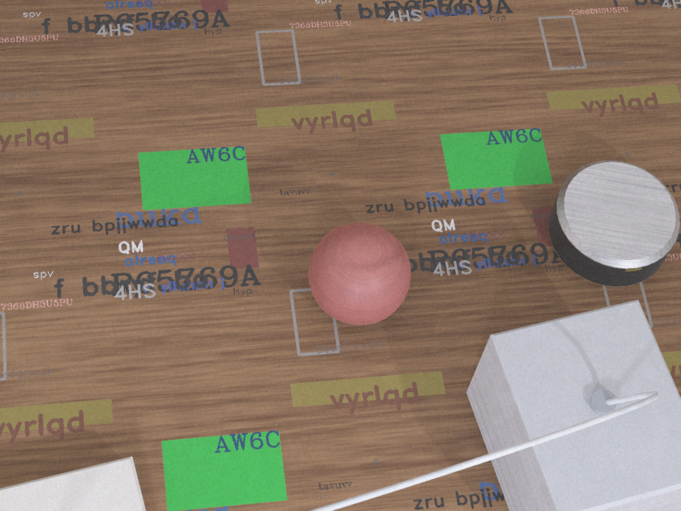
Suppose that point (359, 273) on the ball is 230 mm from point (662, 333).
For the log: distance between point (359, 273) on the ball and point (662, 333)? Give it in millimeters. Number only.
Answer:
230
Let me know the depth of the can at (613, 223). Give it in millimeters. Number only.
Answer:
1040
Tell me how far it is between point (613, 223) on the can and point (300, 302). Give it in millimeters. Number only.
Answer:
225
